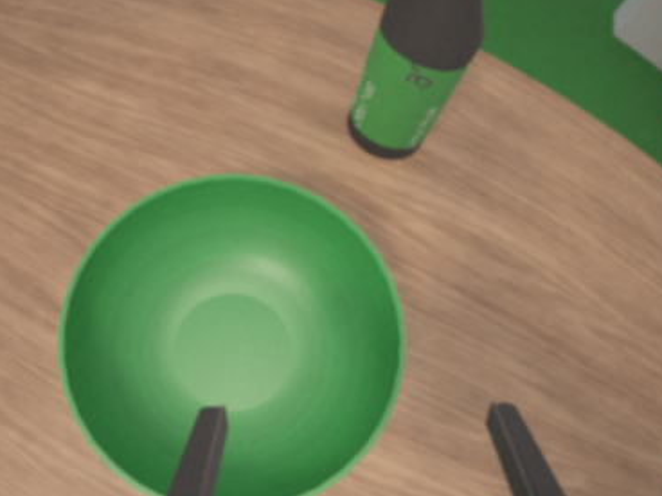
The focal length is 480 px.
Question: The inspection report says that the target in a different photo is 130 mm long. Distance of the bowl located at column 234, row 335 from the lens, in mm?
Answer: 254

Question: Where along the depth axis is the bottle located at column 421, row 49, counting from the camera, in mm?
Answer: 225

